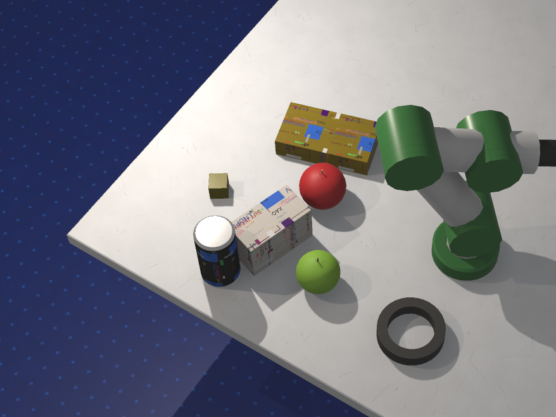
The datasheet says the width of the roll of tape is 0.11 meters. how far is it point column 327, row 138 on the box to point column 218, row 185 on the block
0.21 meters
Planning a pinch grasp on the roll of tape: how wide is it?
0.11 meters
